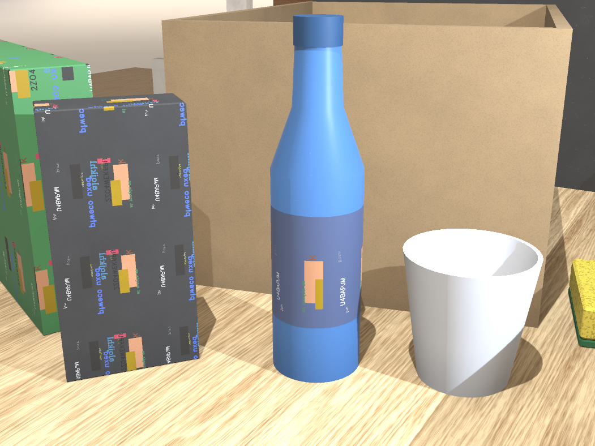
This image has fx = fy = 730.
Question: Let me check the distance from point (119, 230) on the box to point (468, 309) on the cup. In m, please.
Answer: 0.221 m

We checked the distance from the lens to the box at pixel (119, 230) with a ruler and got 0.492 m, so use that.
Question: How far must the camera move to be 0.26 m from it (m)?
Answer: 0.232 m

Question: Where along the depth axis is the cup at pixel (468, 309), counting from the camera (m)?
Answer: 0.461 m

